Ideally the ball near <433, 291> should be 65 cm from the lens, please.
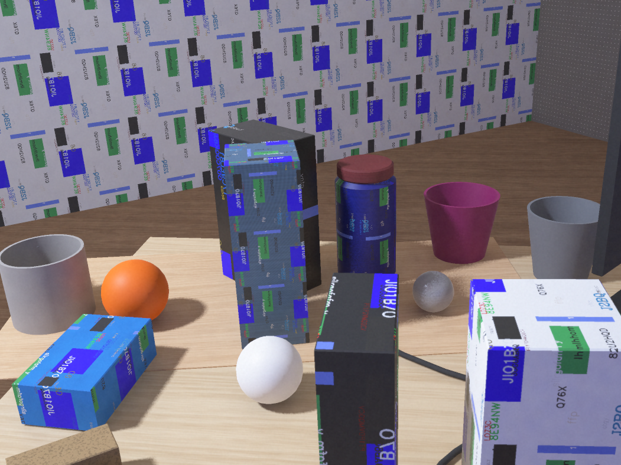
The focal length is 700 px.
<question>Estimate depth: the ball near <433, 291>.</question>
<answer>70.4 cm</answer>
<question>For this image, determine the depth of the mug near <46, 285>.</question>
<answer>70.6 cm</answer>
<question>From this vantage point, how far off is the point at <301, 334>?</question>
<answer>68 cm</answer>
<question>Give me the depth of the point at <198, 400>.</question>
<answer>61 cm</answer>
